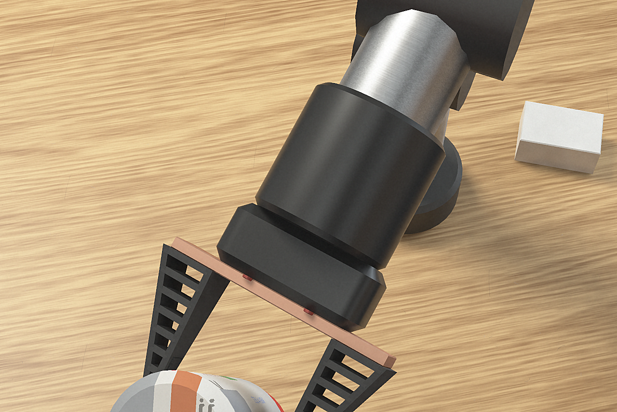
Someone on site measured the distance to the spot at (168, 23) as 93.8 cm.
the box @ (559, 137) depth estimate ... 83.5 cm
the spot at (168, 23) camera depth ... 93.8 cm
